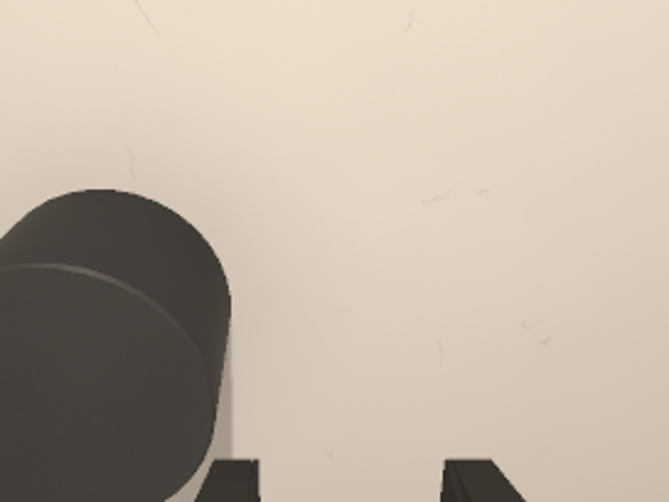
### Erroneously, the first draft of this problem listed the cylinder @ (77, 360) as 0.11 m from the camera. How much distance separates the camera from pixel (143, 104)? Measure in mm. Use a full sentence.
The z-distance from the camera to pixel (143, 104) is 167 millimetres.

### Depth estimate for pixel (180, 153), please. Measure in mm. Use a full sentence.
Along the camera's viewing axis, pixel (180, 153) is 171 millimetres out.

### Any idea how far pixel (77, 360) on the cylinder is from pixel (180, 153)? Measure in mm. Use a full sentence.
The vector from pixel (77, 360) on the cylinder to pixel (180, 153) has a length of 60 millimetres.

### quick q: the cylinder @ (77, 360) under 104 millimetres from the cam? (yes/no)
No

